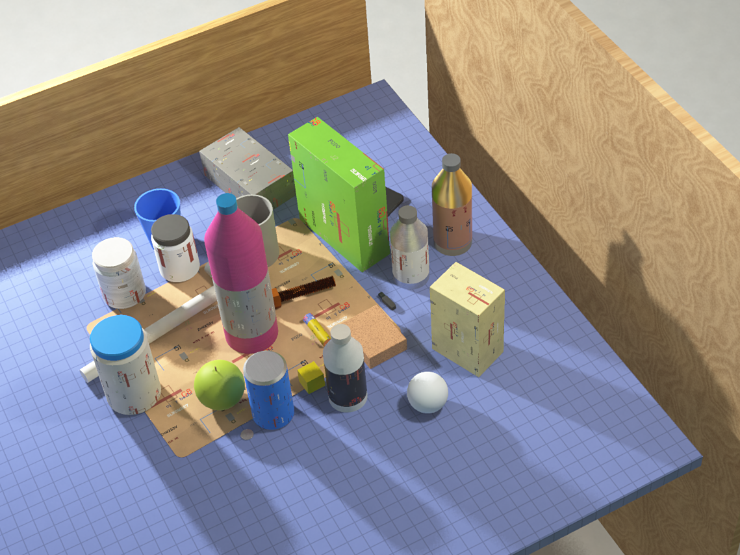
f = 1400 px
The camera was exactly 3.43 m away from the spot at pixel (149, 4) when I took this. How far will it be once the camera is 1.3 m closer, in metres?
2.13
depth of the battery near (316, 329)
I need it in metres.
1.89
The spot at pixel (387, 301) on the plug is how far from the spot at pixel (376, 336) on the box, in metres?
0.08
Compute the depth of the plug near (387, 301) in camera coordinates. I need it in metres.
1.93
